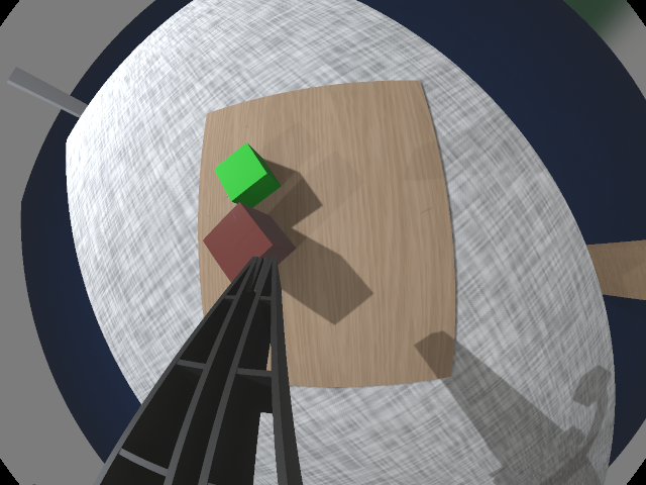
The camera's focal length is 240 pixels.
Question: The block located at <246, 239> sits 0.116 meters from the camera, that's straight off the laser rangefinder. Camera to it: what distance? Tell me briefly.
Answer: The block located at <246, 239> is at a depth of 0.116 meters.

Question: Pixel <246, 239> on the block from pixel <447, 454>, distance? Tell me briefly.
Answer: The vector from pixel <246, 239> on the block to pixel <447, 454> has a length of 0.236 meters.

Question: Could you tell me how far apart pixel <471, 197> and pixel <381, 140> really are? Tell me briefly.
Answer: A straight line from pixel <471, 197> to pixel <381, 140> would be 0.075 meters long.

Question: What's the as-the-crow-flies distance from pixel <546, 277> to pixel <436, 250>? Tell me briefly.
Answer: Measured in 3D, the distance from pixel <546, 277> to pixel <436, 250> is 0.105 meters.

